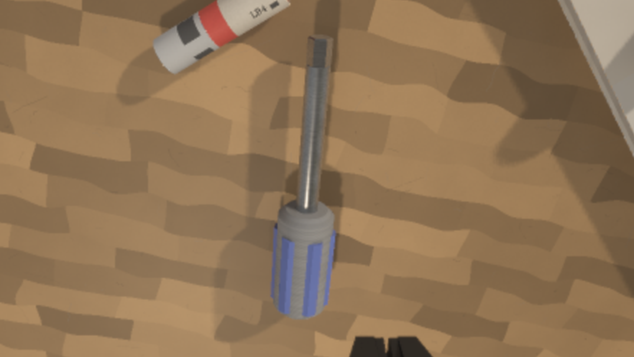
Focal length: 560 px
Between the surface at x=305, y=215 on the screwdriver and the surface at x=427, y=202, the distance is 0.056m.
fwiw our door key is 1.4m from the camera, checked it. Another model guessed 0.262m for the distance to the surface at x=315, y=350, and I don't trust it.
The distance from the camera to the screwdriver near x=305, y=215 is 0.226m.
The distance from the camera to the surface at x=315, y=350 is 0.281m.
